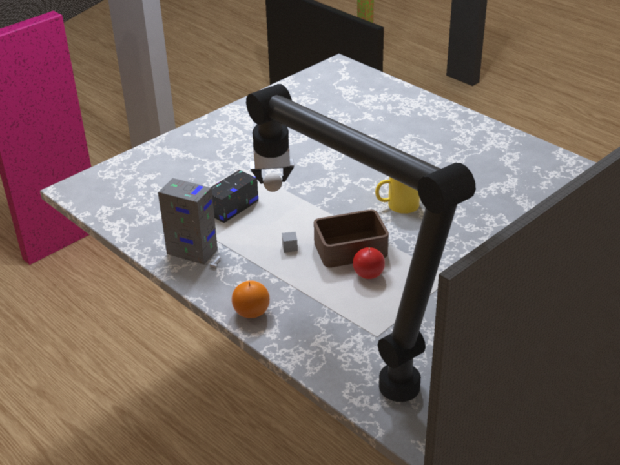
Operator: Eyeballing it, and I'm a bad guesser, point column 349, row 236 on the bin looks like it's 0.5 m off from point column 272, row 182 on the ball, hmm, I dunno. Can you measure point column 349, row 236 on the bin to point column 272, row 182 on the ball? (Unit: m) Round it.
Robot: ~0.4 m
